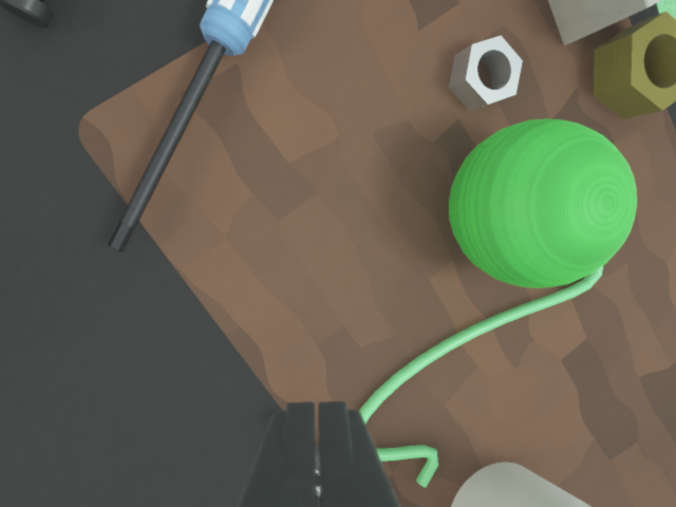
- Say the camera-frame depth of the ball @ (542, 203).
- The camera is 6in from the ball @ (542, 203).
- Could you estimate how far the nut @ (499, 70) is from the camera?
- Roughly 8.1in.
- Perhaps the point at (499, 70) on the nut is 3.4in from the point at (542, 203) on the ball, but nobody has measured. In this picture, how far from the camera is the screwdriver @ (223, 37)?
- Depth: 6.2in.
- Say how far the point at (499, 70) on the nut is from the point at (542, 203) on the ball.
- Roughly 3.3in in a straight line.
